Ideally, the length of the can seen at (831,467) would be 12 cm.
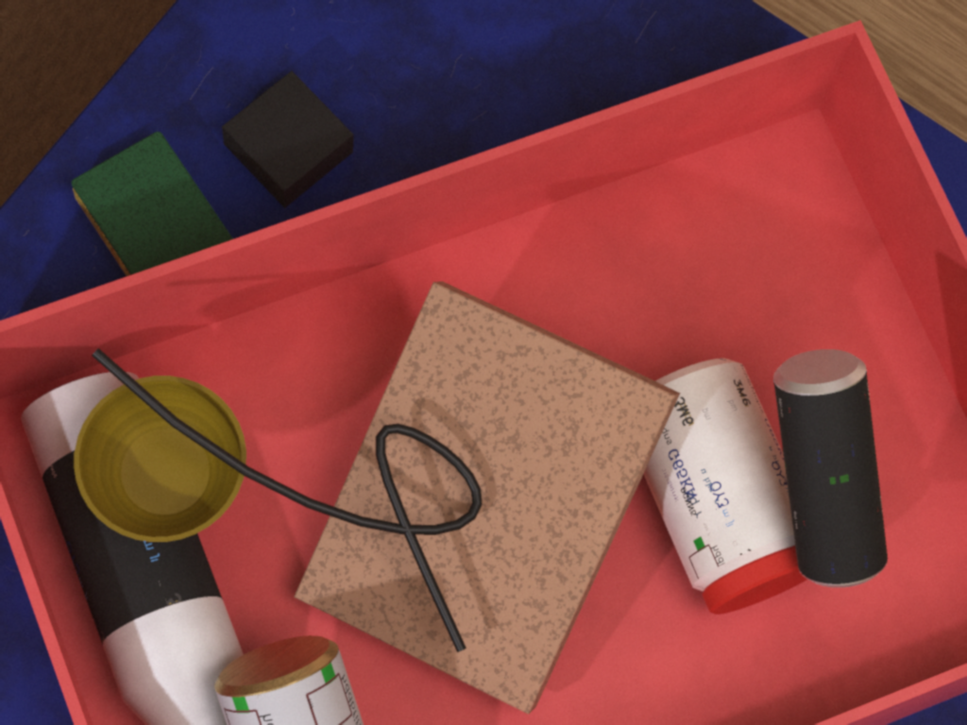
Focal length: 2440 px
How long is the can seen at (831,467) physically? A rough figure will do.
approximately 14 cm
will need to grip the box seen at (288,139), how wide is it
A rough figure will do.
approximately 7 cm
